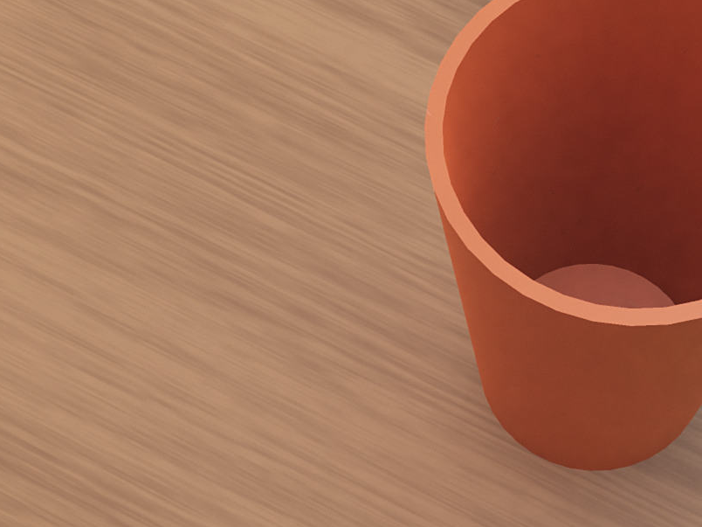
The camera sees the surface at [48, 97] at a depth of 46.8 cm.
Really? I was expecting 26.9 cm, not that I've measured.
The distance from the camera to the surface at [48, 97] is 46.8 cm.
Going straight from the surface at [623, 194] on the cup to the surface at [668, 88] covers 4.1 cm.
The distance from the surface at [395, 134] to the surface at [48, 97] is 8 cm.
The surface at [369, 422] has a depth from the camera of 43.2 cm.
